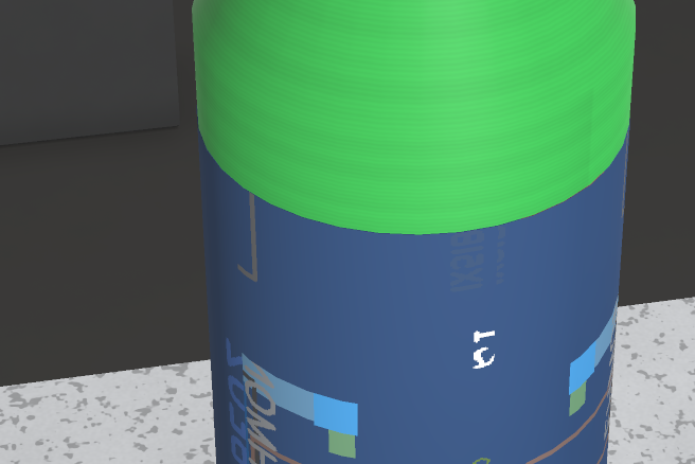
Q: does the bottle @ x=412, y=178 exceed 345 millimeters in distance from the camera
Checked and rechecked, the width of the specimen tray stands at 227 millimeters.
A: nope
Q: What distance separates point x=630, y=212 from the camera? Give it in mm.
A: 1848
